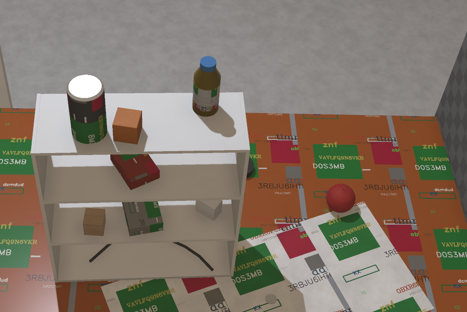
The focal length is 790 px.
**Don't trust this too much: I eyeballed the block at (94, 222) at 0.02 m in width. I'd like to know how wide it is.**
The block at (94, 222): about 0.05 m.

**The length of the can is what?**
Maybe 0.13 m.

